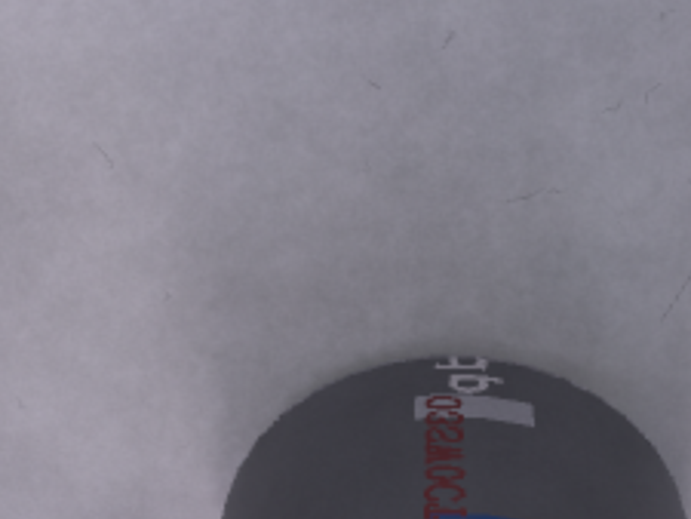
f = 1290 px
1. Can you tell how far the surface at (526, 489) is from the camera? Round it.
16 cm
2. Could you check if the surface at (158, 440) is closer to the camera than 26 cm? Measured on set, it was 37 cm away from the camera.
Nope
